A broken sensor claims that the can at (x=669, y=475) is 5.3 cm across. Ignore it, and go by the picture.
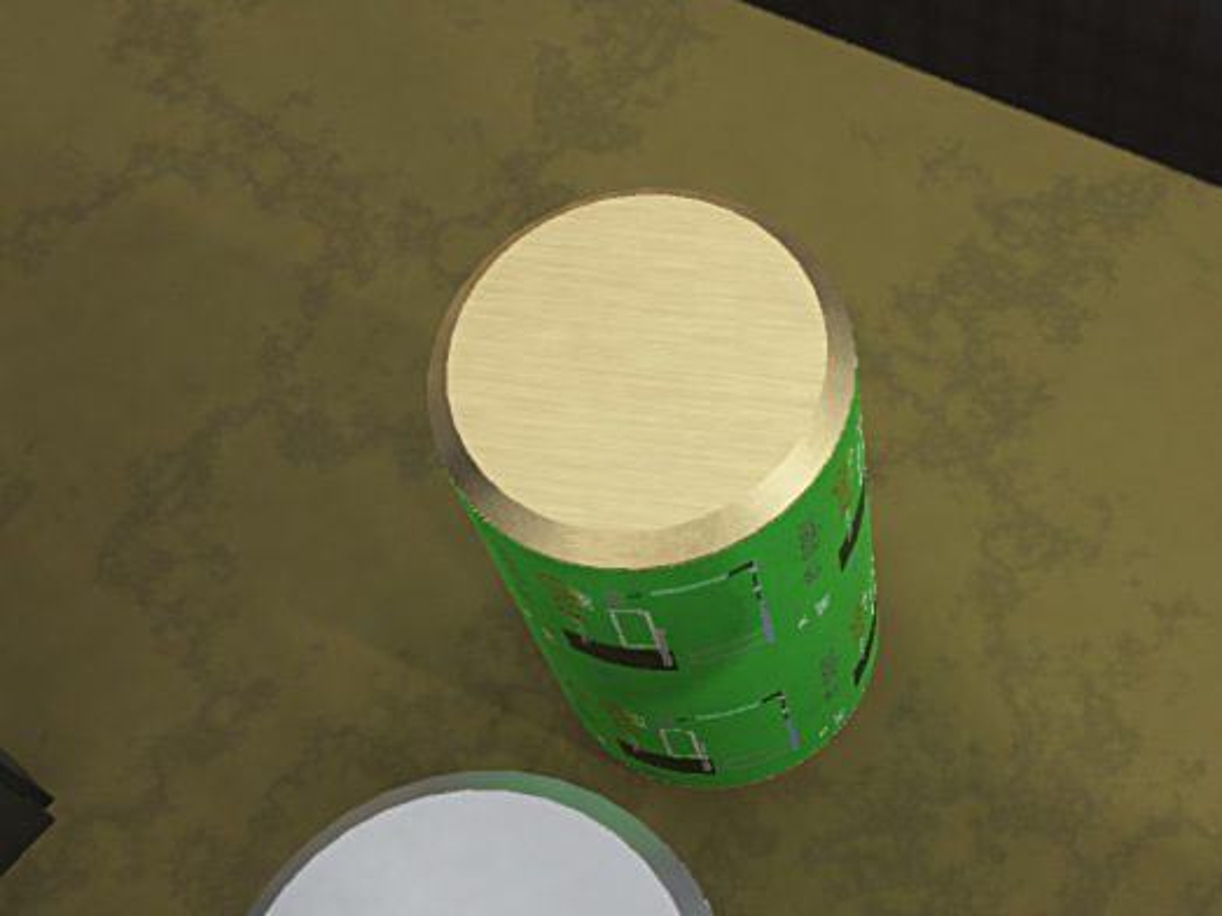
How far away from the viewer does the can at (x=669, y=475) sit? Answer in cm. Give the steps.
Physical size ~ 6.4 cm
Opposite edges: (503, 579), (856, 391)
Size in the image = sqrt((856 - 503)**2 + (579 - 391)**2) = 400 px
Focal length ~ 1910 px
Distance = focal length * physical size / size in the image = 1910 * 6.4 / 400 = 30.6 cm
